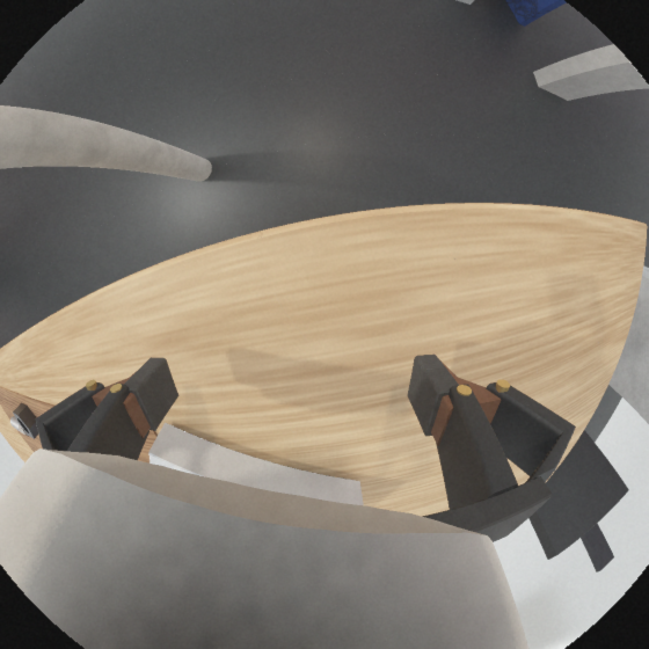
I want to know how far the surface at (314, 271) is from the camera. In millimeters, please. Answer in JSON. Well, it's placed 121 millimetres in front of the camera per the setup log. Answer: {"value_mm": 121}
